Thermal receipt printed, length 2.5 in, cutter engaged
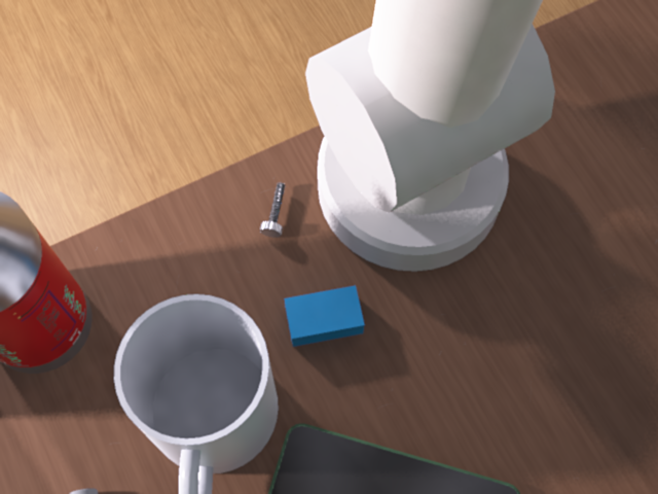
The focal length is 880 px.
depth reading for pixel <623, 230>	23 in
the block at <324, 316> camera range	21 in
